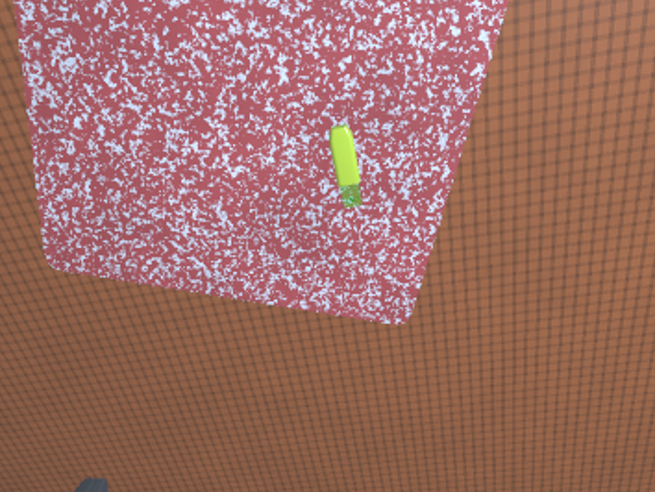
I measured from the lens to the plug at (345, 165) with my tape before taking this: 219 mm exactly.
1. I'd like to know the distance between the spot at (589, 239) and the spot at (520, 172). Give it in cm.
Approx. 5.1 centimetres.
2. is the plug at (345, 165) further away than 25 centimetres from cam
Nope.
